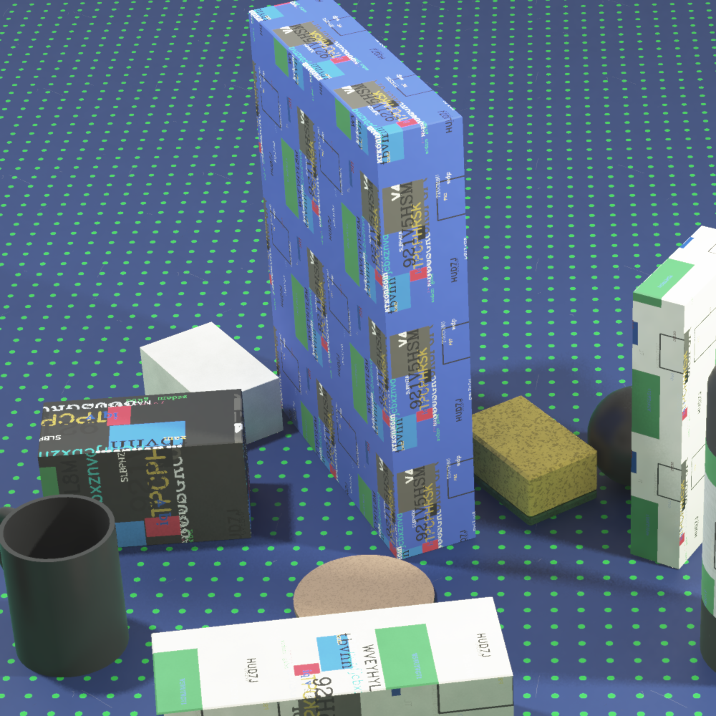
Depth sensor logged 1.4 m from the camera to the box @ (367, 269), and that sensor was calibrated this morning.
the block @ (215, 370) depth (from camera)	1.6 m
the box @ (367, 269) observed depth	1.4 m
